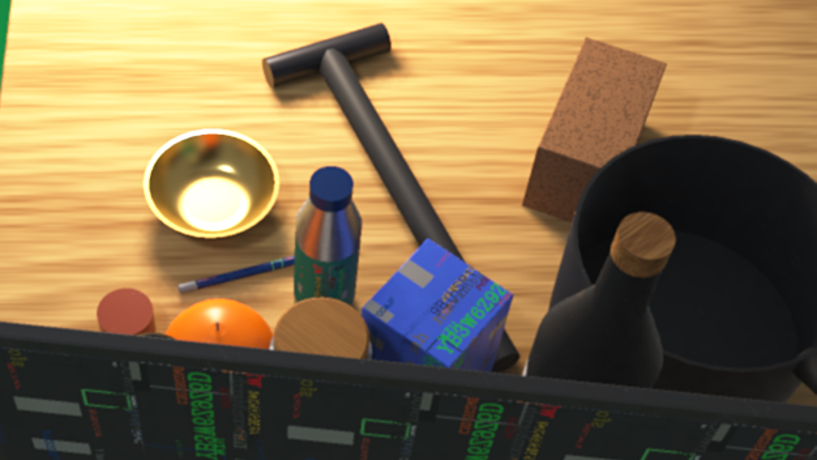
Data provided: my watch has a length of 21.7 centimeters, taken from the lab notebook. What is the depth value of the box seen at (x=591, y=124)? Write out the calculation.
True size: about 14.4 cm
Endpoints: (556, 217), (627, 51)
Size in pixels = sqrt((627 - 556)^2 + (217 - 51)^2) = 181 px
Focal length: about 1320 px
Depth = focal length * true size / size in pixels = 1320 * 14.4 / 181 = 105.0 cm
